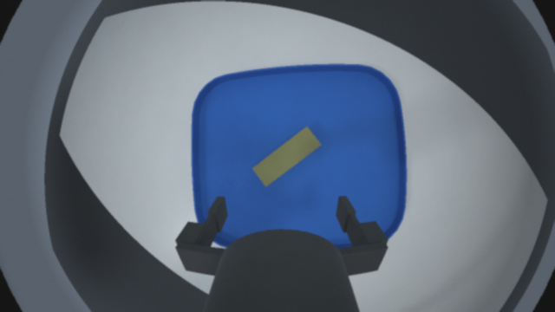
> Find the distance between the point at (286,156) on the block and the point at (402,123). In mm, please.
approx 152 mm
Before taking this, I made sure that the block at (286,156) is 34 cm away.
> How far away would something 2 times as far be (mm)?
That comes to 680 mm.
